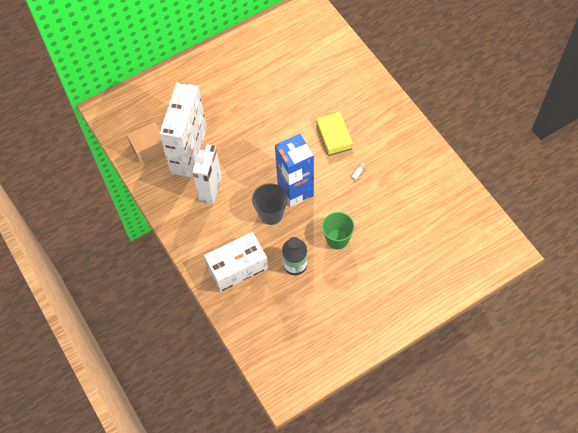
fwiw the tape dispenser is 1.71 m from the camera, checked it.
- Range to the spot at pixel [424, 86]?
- 3.49 m.
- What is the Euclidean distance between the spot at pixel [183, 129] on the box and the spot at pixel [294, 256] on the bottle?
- 0.41 m.
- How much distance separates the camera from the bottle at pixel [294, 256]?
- 2.11 m.
